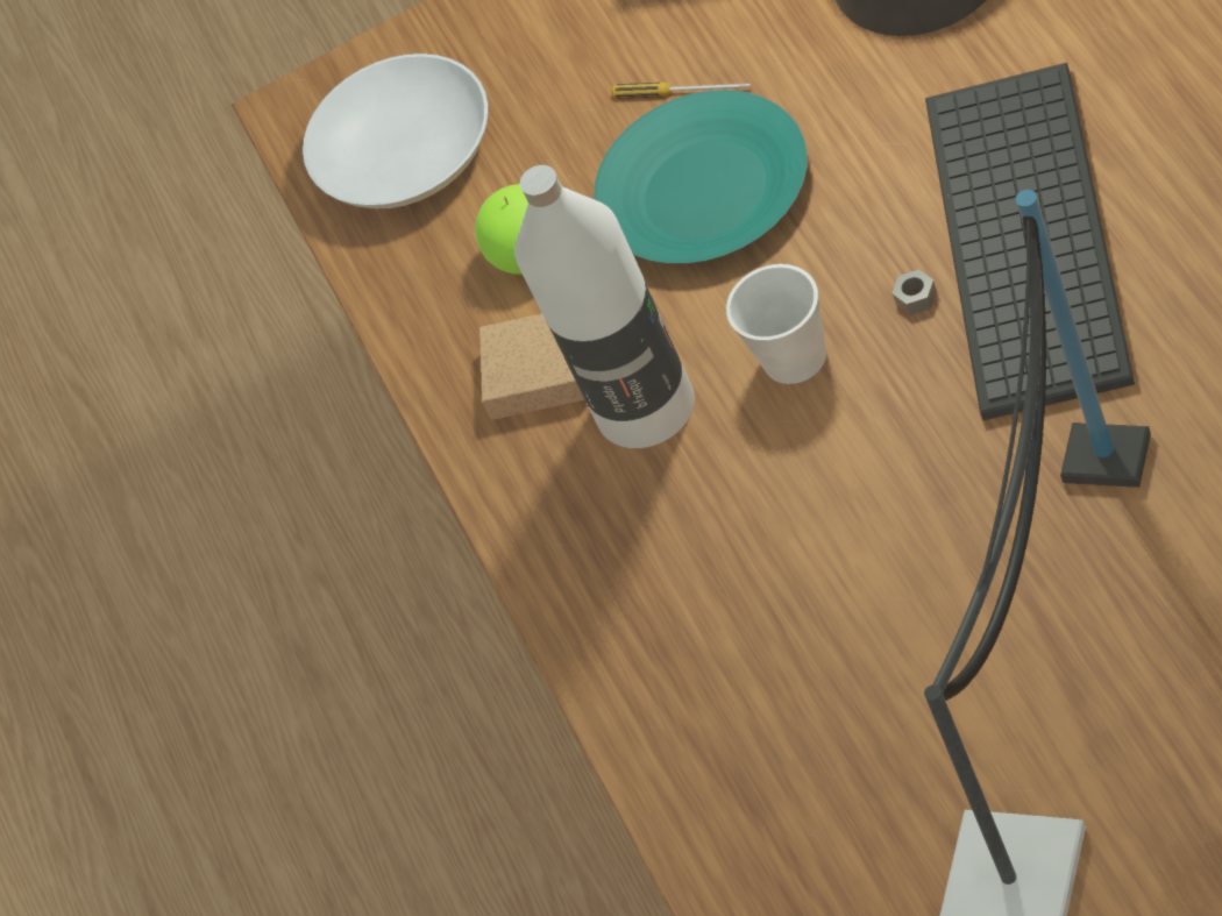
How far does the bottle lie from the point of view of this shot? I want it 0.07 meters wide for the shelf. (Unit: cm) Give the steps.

True span ≈ 8.7 cm
Edges: (549, 327), (645, 281)
Span in the image = sqrt((645 - 549)^2 + (327 - 281)^2) = 106 px
Focal length ≈ 3710 px
Distance from the camera = focal length * true span / span in the image = 3710 * 8.7 / 106 = 304.5 cm
